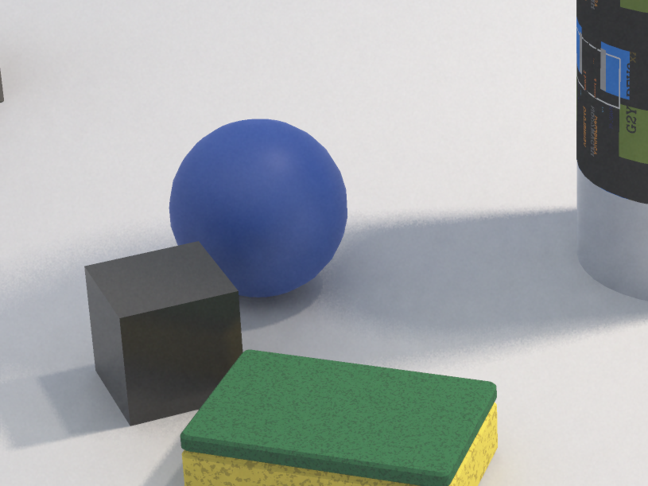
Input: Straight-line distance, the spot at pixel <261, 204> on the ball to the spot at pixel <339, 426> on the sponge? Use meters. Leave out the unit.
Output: 0.122
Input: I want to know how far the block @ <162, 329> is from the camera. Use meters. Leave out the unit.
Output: 0.751
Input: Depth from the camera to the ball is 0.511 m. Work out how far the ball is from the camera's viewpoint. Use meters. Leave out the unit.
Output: 0.511
